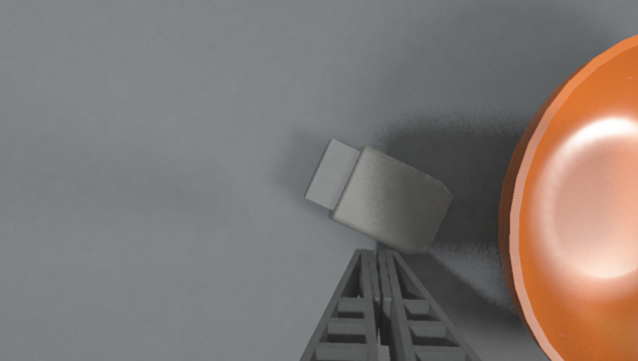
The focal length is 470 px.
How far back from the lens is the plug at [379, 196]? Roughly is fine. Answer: 0.16 m
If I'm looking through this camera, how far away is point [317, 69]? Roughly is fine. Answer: 0.17 m
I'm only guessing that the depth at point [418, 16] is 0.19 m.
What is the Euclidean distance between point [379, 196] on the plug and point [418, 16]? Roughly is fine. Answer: 0.07 m
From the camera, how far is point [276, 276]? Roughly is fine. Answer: 0.17 m
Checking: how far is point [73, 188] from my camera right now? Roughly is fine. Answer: 0.16 m
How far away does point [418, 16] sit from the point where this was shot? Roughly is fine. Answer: 0.17 m
